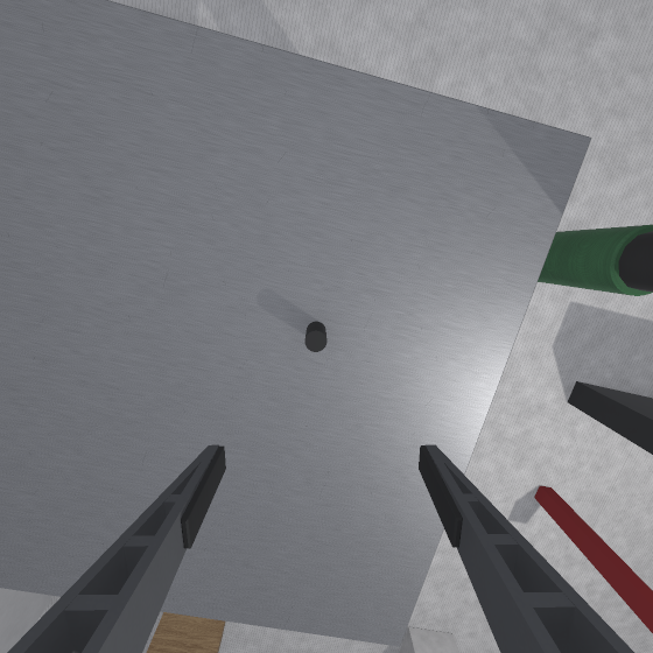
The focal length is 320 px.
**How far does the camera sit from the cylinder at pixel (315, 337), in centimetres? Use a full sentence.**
In camera coordinates, the cylinder at pixel (315, 337) has a depth of 39 cm.

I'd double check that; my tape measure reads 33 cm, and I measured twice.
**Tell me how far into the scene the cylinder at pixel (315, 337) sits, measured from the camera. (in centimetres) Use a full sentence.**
The distance between the lens and the cylinder at pixel (315, 337) is 33 cm.

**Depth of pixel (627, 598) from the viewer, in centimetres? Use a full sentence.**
Relative to the camera, pixel (627, 598) sits at a depth of 91.4 cm.

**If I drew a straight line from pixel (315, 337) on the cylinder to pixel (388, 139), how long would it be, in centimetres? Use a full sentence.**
The straight-line distance between pixel (315, 337) on the cylinder and pixel (388, 139) is 21.5 cm.

